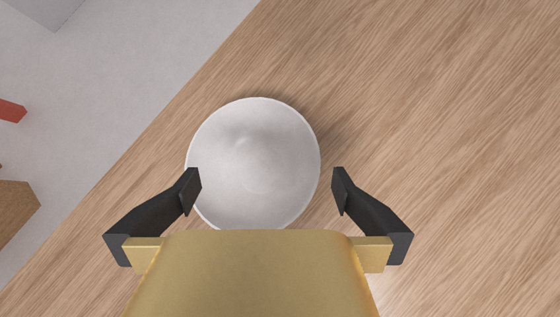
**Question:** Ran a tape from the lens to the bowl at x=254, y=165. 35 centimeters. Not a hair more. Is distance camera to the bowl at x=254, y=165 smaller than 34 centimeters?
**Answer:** no

